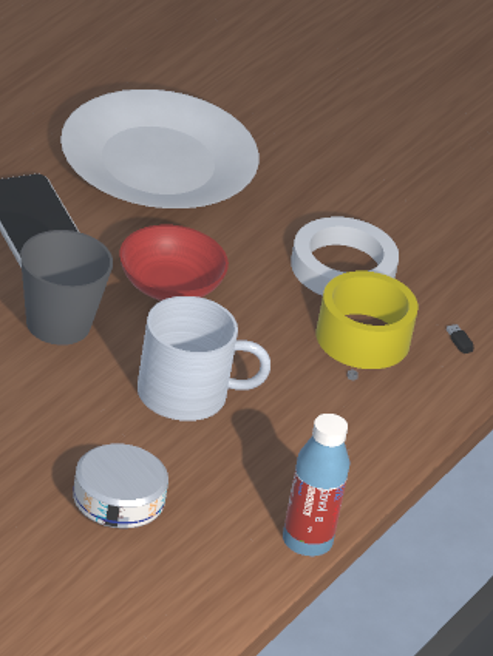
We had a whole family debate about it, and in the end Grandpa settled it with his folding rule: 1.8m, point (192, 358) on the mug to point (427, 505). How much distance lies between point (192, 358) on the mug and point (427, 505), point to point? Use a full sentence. Measured in 3D, the distance from point (192, 358) on the mug to point (427, 505) is 1.8m.
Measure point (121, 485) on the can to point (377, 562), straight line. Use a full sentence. The segment joining point (121, 485) on the can and point (377, 562) has a length of 1.77m.
